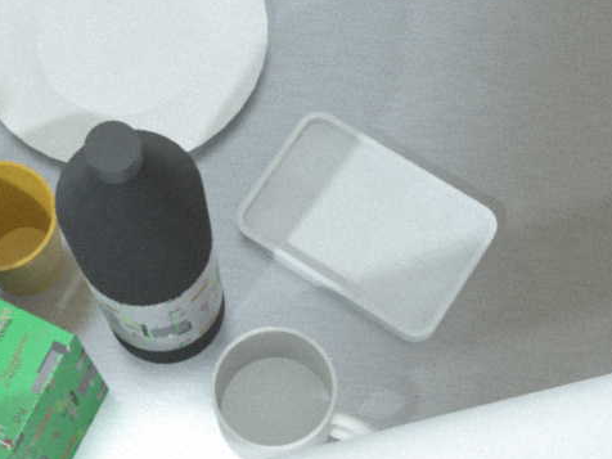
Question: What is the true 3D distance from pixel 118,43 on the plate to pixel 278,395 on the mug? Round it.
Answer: about 0.31 m

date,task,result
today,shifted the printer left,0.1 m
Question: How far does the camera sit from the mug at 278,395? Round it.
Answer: about 1 m

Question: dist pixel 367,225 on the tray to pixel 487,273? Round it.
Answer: about 0.1 m

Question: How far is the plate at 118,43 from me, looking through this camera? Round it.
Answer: about 1.09 m

